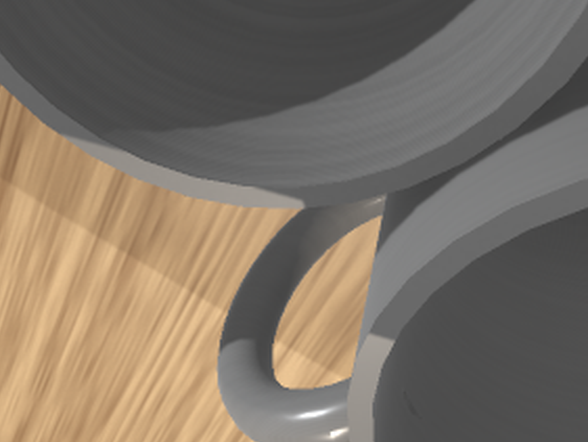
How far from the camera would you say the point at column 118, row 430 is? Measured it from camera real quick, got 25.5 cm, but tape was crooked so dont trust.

28.6 cm

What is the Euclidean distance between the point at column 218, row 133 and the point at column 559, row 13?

4.2 cm

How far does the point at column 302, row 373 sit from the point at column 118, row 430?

7.1 cm

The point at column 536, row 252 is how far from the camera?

18.8 cm

